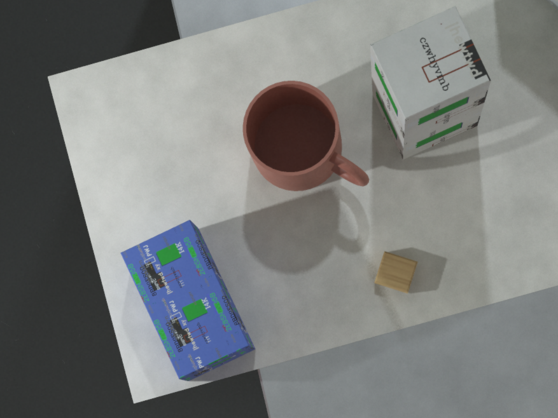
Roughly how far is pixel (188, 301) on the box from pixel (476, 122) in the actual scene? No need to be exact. 0.3 metres
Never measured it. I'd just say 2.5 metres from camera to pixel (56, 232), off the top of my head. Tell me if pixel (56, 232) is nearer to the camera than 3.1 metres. yes
